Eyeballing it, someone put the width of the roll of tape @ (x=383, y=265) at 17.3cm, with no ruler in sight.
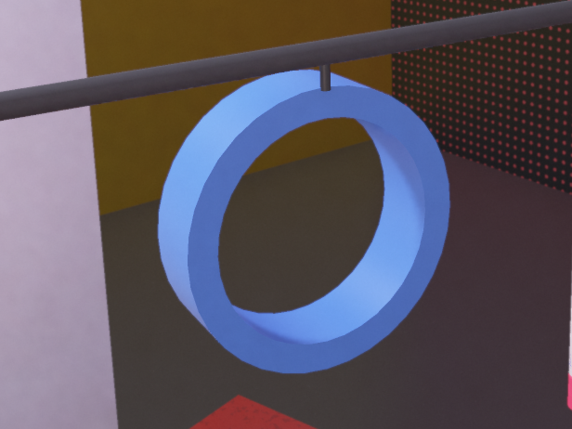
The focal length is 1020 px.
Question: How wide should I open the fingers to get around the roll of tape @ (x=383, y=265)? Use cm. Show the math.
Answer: Depth ≈ 32.0 cm
Opposite edges: (199, 322), (411, 110)
Size in pixels = √((411 - 199)² + (322 - 110)²) = 300 px
True size = depth × size in pixels / focal length = 32.0 × 300 / 1020 = 9.4 cm
